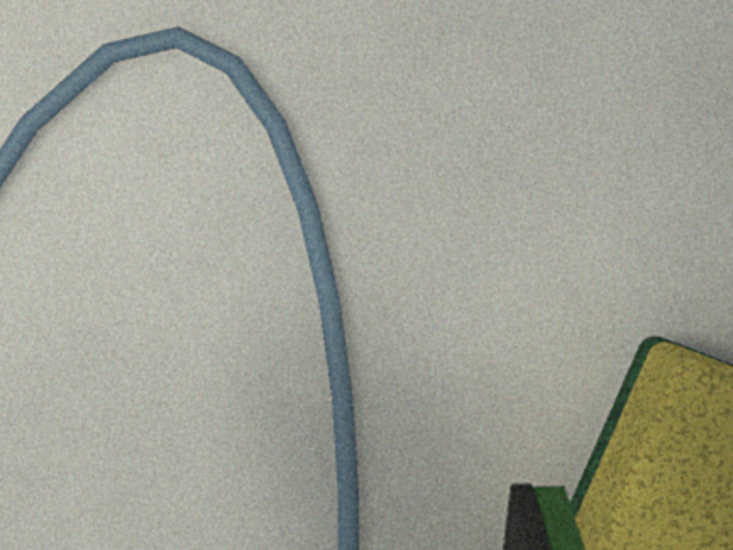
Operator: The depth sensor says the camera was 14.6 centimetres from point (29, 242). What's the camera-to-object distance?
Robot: 14.6 centimetres
